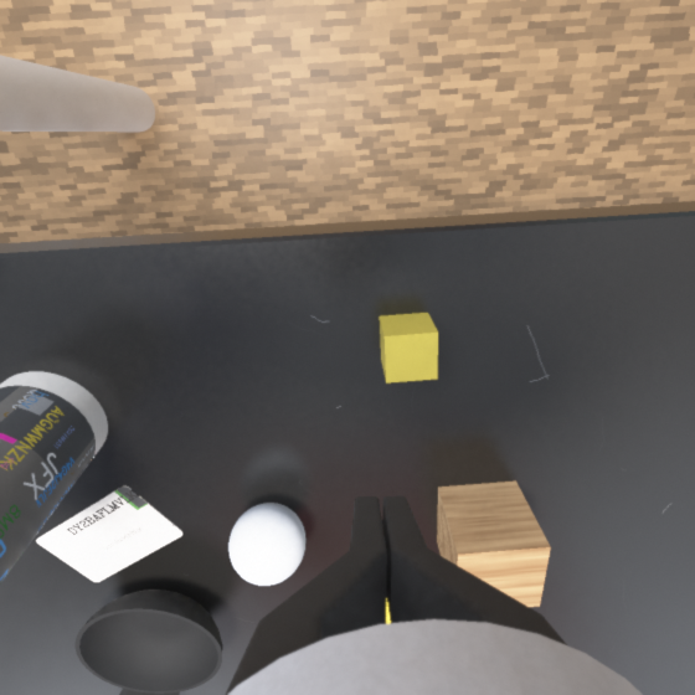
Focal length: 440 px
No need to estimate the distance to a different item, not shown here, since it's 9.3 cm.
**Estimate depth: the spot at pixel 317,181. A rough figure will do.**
Close to 105 cm.

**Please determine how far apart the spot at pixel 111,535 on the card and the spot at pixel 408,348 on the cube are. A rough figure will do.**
Somewhere around 24 cm.

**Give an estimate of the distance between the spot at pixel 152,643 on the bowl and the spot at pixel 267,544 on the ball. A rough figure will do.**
Straight line: 18 cm.

